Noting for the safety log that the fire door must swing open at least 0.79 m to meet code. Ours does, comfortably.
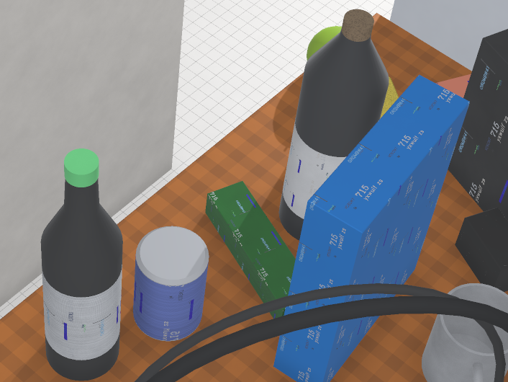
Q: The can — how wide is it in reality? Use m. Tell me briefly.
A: Roughly 0.071 m.
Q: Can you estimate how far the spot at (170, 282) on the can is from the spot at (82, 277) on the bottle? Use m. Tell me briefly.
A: roughly 0.122 m
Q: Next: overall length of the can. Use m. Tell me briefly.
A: Somewhere around 0.126 m.
